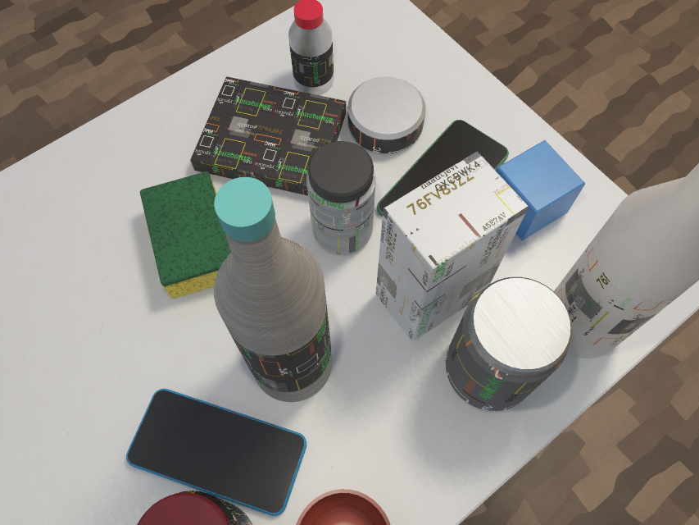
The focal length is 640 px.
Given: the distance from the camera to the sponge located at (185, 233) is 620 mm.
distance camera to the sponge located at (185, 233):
620 mm.
